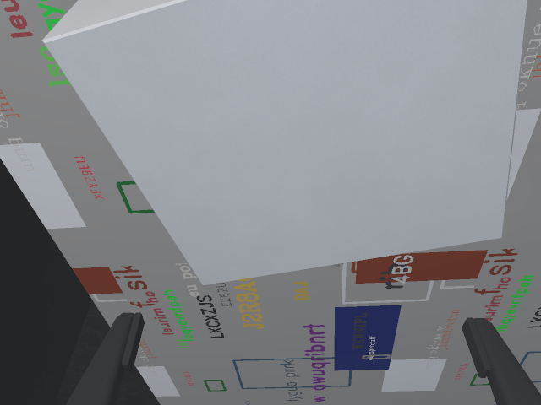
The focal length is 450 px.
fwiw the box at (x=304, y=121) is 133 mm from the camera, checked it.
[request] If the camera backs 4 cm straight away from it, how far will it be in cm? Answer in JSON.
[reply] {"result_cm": 17.3}
